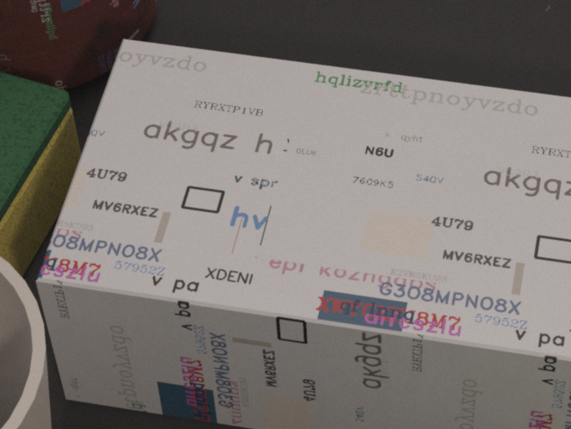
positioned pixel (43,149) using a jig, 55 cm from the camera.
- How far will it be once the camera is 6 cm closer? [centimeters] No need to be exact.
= 49
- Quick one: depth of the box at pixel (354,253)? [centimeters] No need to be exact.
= 49
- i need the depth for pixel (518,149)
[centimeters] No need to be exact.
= 51
